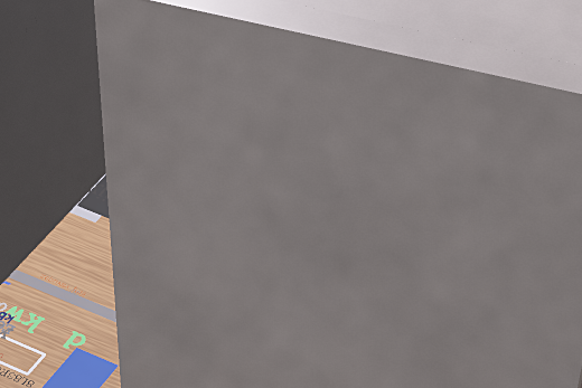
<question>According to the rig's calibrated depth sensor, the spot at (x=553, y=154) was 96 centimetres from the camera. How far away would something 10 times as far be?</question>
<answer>960 centimetres.</answer>
